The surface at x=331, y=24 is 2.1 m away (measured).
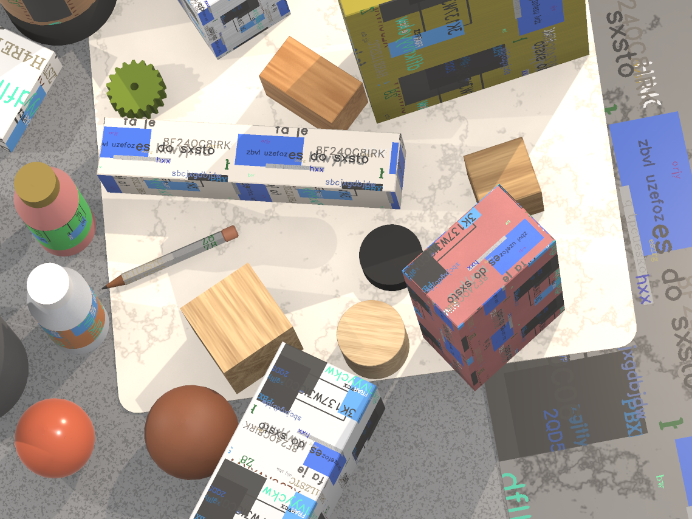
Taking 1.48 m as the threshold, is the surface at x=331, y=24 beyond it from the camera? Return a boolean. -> True
